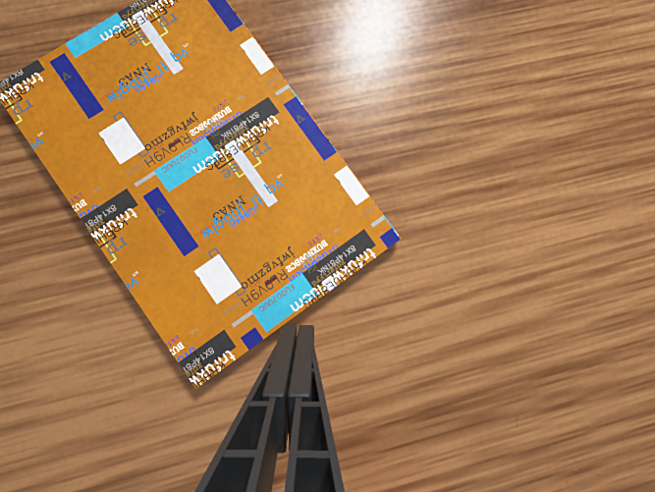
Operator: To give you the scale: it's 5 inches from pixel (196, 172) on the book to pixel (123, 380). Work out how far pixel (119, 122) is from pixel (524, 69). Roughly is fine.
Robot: 10 inches
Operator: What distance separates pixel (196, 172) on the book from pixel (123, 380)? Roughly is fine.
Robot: 5 inches
